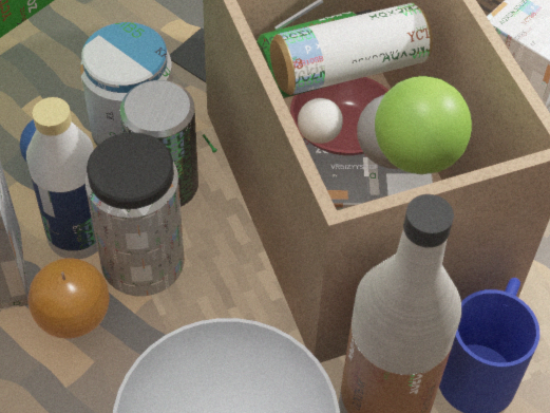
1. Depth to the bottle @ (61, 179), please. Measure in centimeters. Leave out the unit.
93.1
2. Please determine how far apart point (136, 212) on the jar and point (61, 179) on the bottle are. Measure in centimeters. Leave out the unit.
7.7
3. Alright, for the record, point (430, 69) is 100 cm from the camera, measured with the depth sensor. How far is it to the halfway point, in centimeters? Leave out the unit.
50
